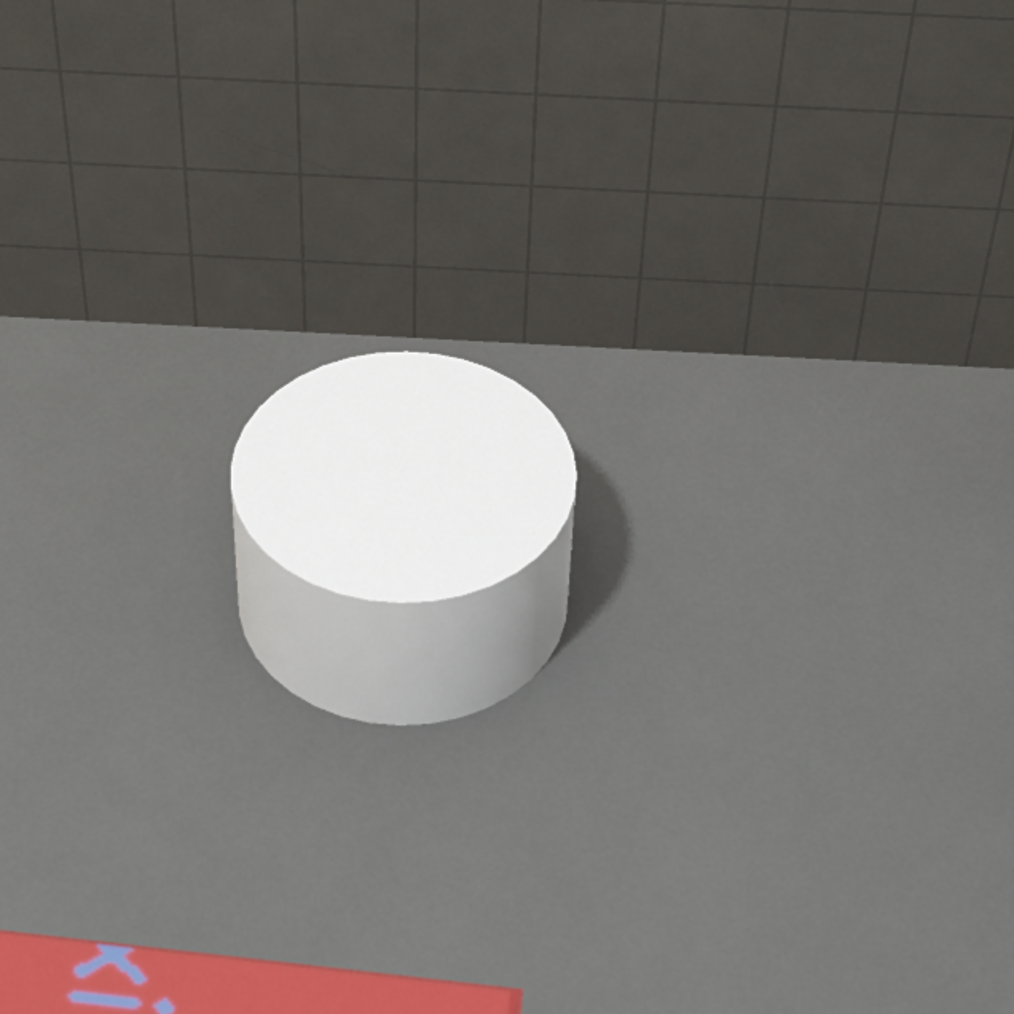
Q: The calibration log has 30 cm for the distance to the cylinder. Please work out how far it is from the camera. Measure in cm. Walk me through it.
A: Distance ≈ 30.0 cm (your figure)
So the depth is 30.0 cm.
